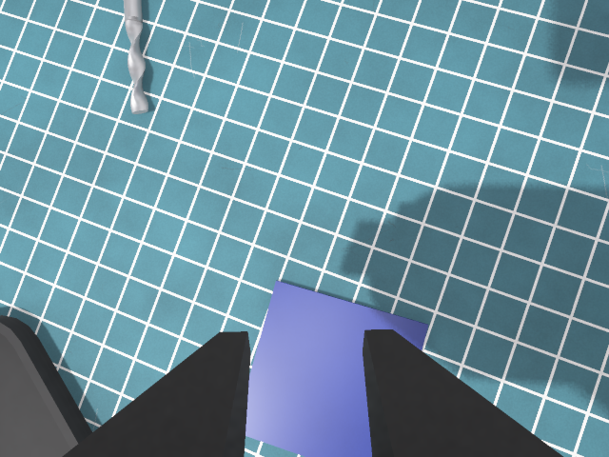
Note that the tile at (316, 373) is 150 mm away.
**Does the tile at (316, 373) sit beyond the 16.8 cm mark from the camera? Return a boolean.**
false

